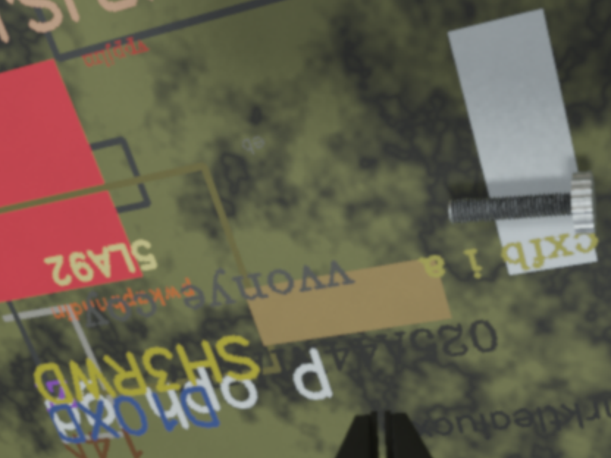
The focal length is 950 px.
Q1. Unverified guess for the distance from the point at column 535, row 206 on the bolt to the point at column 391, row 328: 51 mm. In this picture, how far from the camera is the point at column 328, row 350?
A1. 261 mm

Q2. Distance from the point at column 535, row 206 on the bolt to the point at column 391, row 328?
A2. 57 mm

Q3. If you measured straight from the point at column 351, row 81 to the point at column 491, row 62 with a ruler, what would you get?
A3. 34 mm

